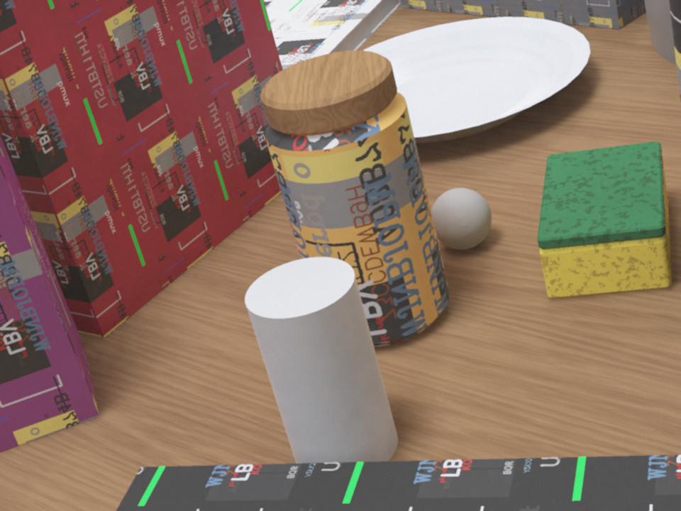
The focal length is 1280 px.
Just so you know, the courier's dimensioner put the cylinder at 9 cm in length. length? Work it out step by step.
Actual size ≈ 9.0 cm (your figure)
So the length is 9.0 cm.
